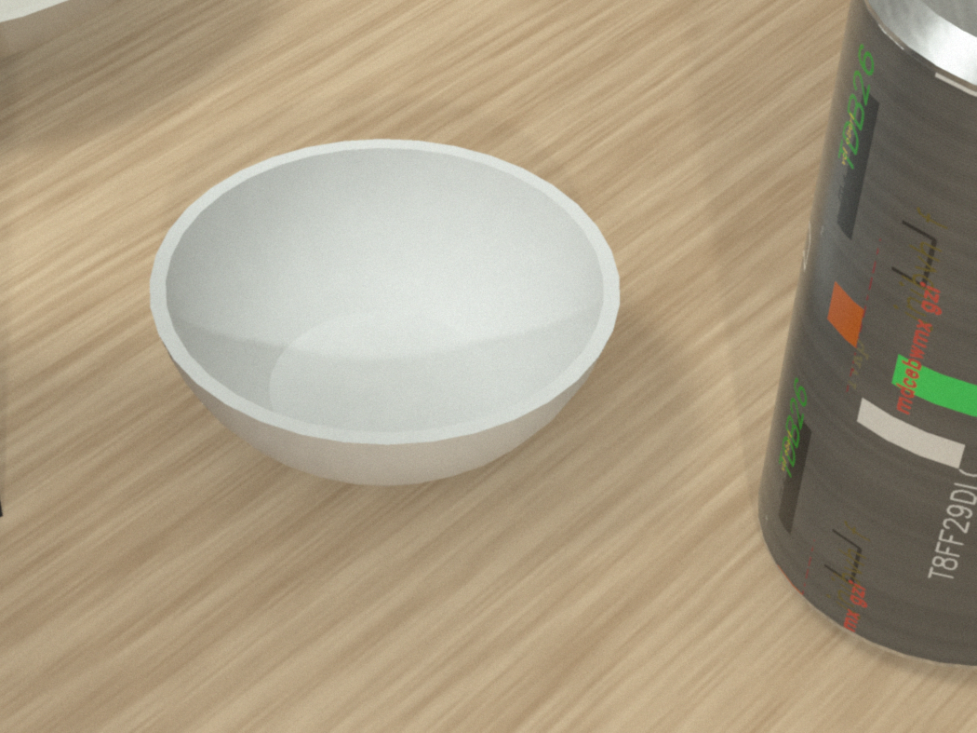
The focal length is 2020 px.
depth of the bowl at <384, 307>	415 millimetres
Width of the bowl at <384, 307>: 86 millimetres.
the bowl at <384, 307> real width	86 millimetres
